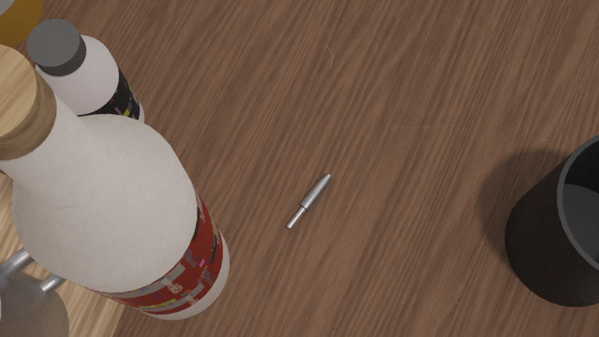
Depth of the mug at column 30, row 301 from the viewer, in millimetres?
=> roughly 416 millimetres
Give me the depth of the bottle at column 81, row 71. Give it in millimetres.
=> roughly 417 millimetres
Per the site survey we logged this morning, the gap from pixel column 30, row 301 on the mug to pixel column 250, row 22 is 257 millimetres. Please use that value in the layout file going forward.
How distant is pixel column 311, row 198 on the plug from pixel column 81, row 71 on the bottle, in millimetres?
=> roughly 174 millimetres
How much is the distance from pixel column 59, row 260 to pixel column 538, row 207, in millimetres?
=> roughly 273 millimetres
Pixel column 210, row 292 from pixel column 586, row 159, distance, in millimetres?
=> roughly 250 millimetres
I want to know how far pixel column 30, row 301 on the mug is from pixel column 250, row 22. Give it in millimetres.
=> 257 millimetres
